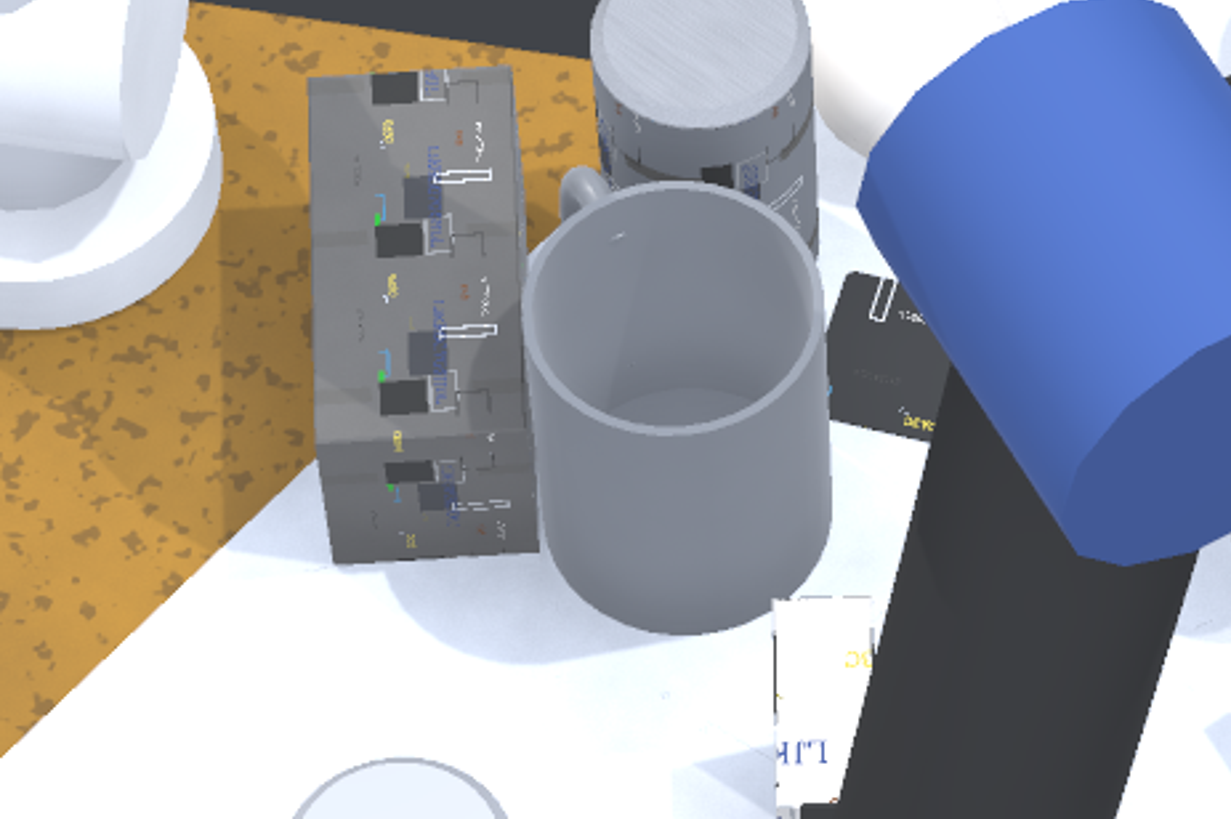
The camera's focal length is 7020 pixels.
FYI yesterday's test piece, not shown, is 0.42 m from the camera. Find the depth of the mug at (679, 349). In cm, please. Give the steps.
Physical size ≈ 14.1 cm
Edge pixels: (668, 181), (686, 633)
Size in the image = √((686 - 668)² + (633 - 181)²) = 452 px
Depth = focal length × physical size / size in the image = 7020 × 14.1 / 452 = 219.0 cm
